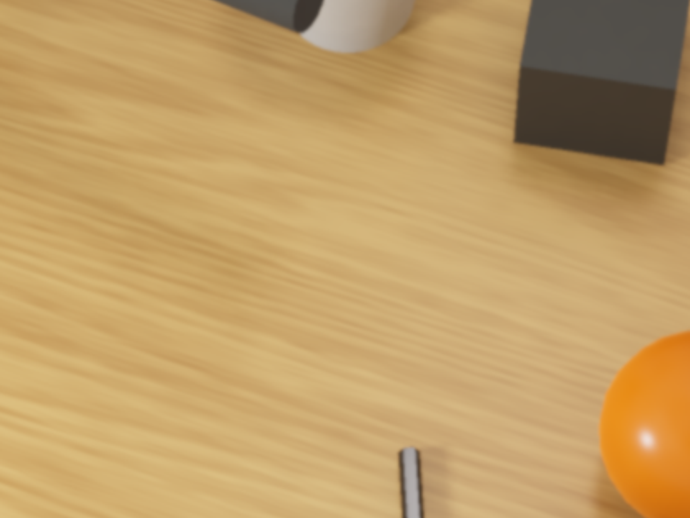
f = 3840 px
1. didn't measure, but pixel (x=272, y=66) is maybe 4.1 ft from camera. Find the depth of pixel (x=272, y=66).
4.8 ft.
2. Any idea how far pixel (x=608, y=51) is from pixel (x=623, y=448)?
0.5 ft.
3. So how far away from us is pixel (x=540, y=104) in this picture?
4.6 ft.
